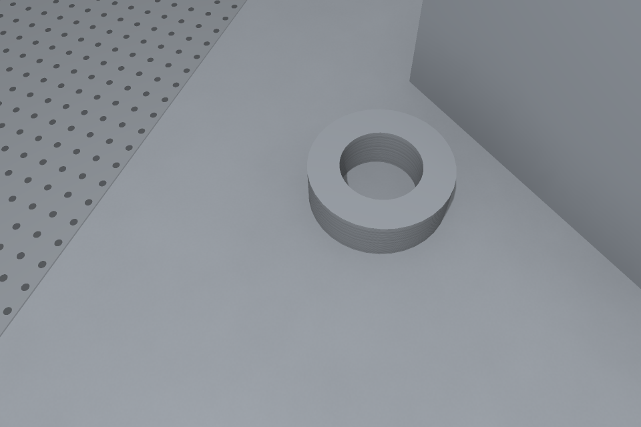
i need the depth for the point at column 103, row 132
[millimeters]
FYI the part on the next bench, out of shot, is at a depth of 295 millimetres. 1249 millimetres.
